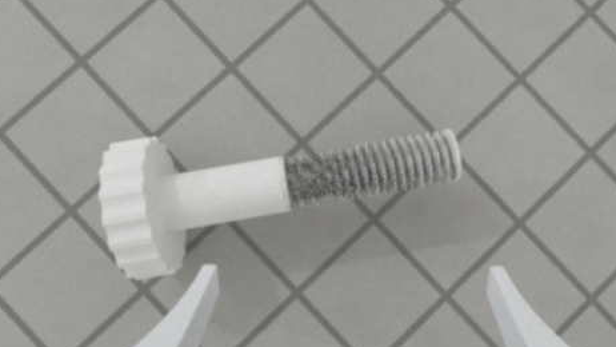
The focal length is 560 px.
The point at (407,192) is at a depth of 22cm.
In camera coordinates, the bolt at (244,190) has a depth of 19cm.
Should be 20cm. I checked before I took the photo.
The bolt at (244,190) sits 20cm from the camera.
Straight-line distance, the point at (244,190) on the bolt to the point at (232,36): 8cm.
